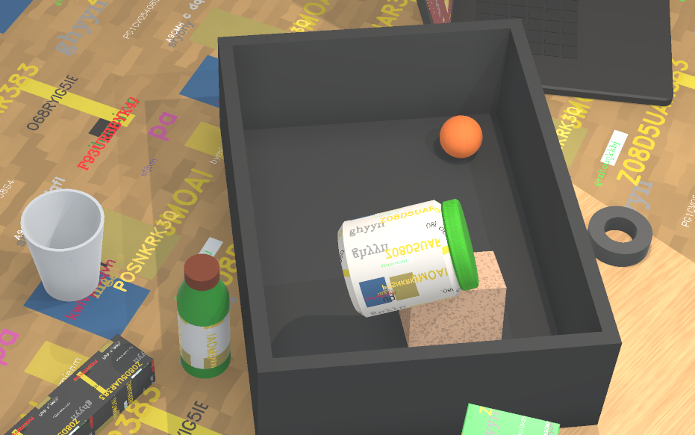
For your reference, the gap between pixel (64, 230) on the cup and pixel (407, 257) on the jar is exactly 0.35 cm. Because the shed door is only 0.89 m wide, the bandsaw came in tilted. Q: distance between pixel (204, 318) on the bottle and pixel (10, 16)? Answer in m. 0.54 m.
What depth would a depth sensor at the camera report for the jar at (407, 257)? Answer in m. 1.28 m.
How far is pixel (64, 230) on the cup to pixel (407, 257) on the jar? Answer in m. 0.35 cm can't be right. It looks like about 0.35 m.
